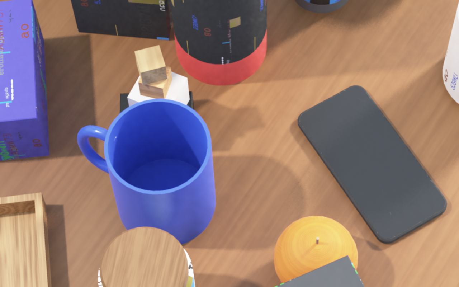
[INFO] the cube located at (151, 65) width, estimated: 2.3 centimeters
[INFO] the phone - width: 7.4 centimeters
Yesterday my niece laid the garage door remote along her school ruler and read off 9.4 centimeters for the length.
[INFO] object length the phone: 15.2 centimeters
